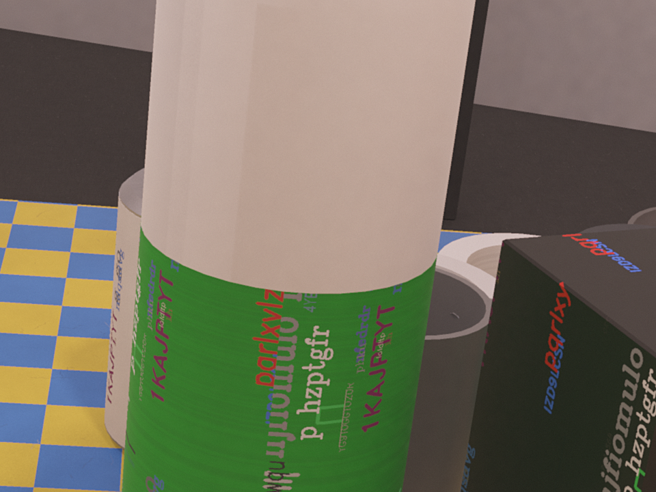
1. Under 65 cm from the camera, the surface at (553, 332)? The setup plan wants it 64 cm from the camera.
Yes
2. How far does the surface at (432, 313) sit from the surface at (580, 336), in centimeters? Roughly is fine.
About 17 cm
